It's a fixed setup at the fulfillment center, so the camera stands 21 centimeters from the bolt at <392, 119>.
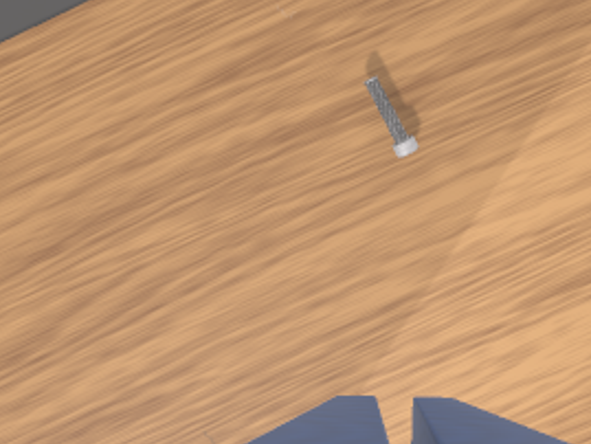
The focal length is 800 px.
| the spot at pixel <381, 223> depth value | 22 centimeters |
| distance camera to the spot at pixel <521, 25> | 21 centimeters |
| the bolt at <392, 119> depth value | 21 centimeters |
